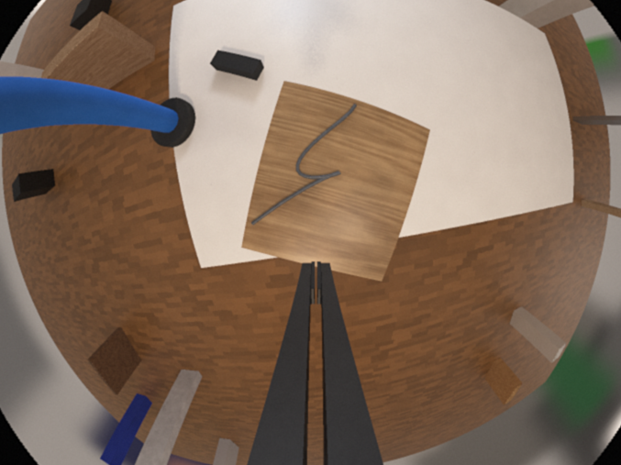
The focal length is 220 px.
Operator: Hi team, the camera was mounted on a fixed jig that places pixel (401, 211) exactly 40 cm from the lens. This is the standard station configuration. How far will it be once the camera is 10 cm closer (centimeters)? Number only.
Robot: 30
